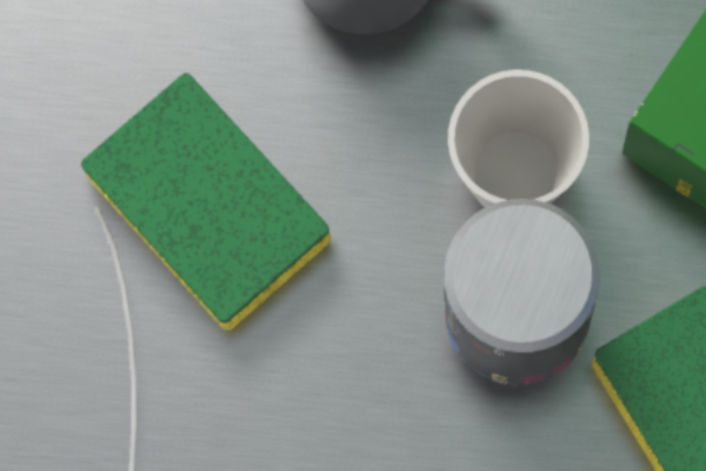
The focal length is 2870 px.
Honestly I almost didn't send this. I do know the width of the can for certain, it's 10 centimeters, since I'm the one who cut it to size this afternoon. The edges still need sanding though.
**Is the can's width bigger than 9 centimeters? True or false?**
True

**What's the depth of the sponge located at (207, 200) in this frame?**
Roughly 202 centimeters

